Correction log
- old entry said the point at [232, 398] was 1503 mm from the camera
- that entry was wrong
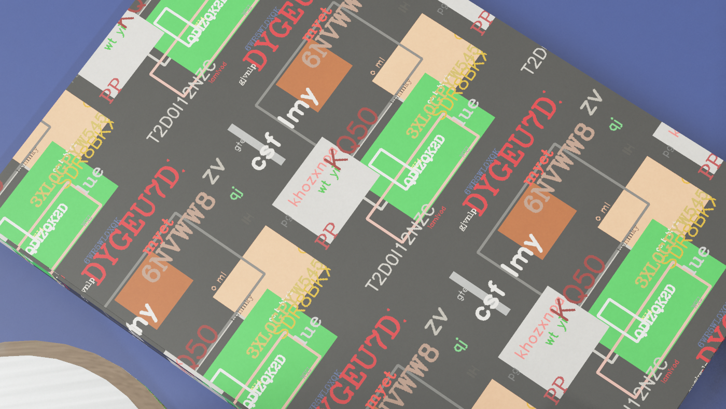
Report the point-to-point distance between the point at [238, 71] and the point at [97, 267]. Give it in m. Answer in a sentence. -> My estimate is 0.065 m.
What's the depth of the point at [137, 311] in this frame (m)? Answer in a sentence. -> Its depth is about 0.488 m.
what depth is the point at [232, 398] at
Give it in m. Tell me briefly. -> Approximately 0.481 m.
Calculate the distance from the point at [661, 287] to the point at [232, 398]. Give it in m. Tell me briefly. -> Just about 0.113 m.
